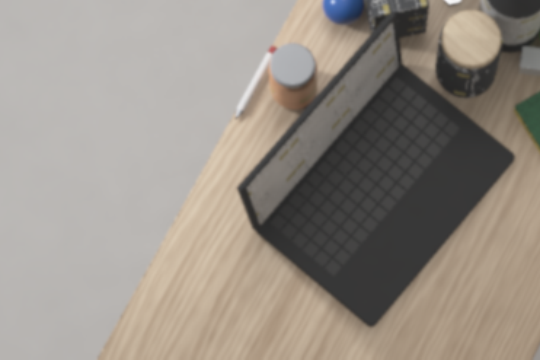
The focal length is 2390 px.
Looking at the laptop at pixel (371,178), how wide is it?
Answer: 0.3 metres
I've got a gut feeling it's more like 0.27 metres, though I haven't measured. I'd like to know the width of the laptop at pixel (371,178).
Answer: 0.3 metres
